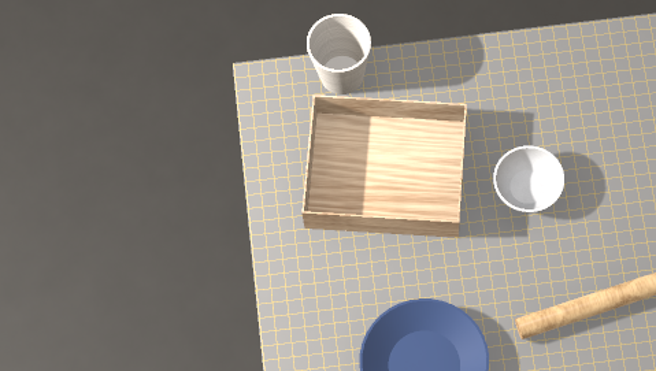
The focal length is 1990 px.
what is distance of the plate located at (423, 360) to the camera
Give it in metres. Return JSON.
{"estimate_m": 2.23}
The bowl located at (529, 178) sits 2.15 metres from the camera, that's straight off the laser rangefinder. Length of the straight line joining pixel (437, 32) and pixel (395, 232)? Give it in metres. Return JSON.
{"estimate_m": 0.77}
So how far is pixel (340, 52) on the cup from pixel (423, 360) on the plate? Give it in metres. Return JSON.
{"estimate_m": 0.36}
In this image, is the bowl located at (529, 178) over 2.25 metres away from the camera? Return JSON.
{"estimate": false}
